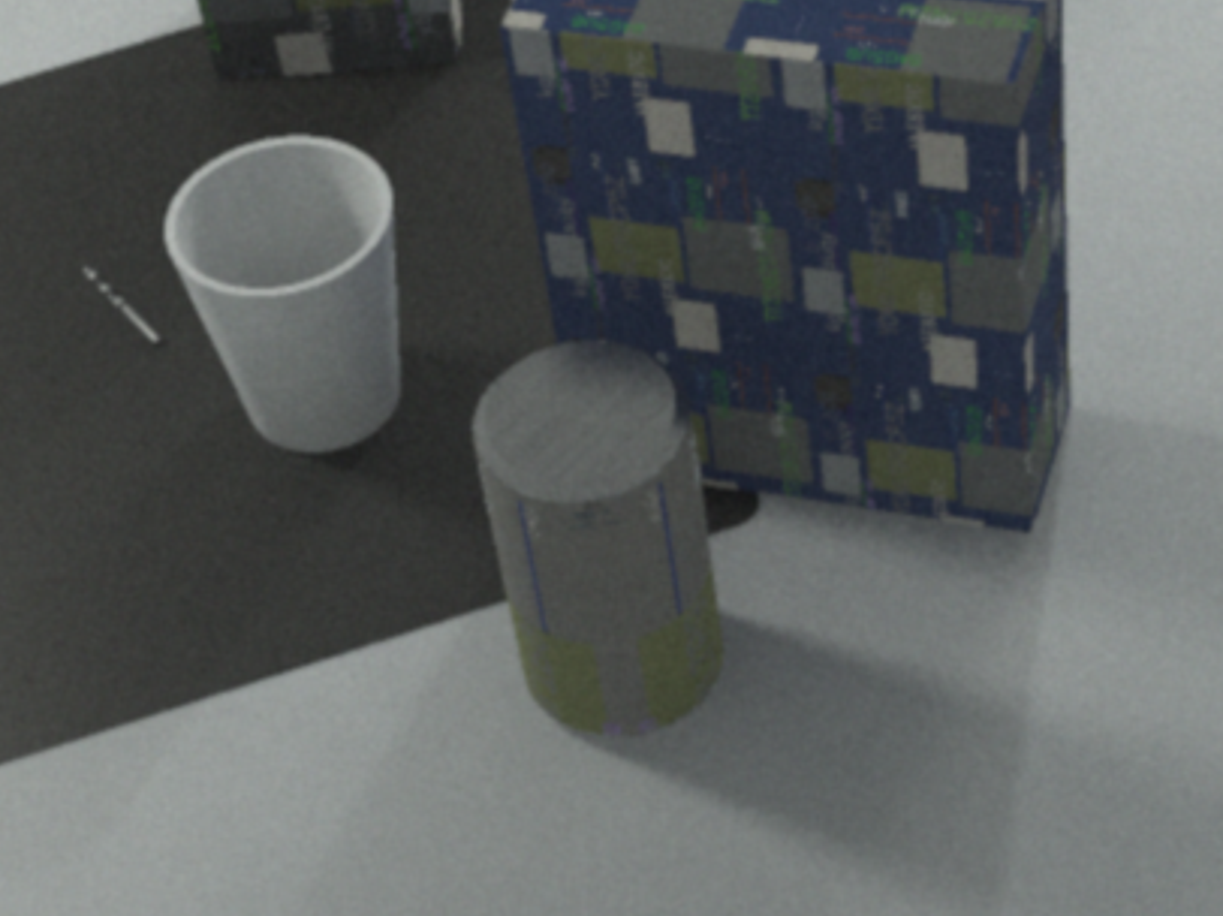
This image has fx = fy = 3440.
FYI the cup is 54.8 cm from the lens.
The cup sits 54.8 cm from the camera.
